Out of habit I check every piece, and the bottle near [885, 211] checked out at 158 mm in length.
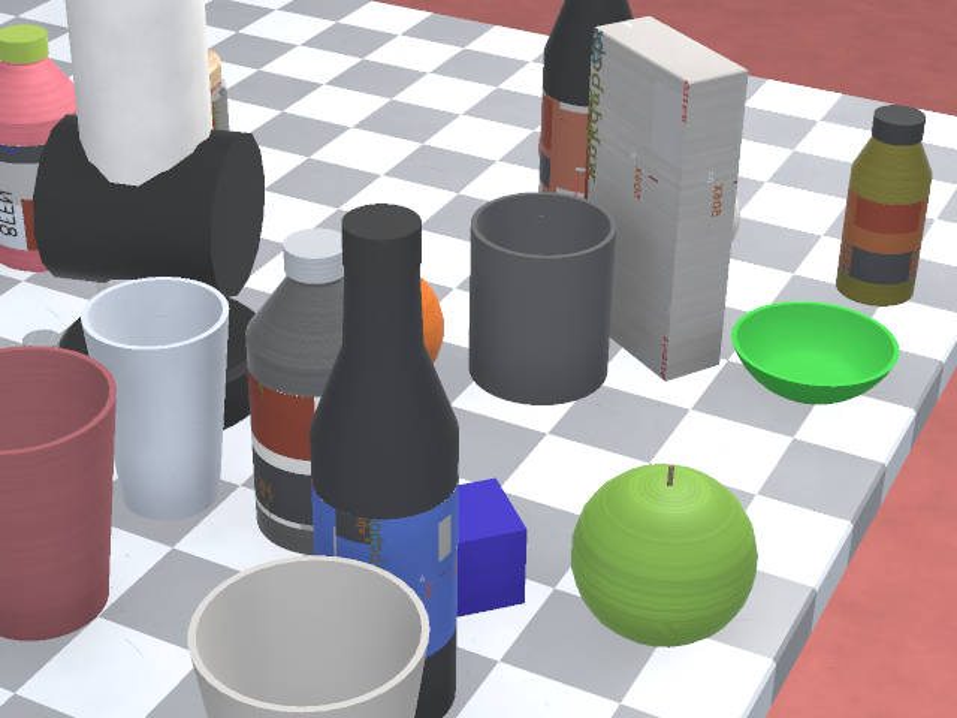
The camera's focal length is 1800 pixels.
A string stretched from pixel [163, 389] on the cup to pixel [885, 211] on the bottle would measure 595 mm.
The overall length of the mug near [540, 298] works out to 158 mm.
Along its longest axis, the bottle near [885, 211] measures 158 mm.
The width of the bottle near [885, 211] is 62 mm.
